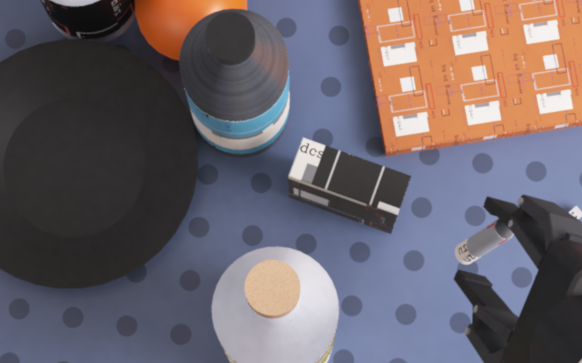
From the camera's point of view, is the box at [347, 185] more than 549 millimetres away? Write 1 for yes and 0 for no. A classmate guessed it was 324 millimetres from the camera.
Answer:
1
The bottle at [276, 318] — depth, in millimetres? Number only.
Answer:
997
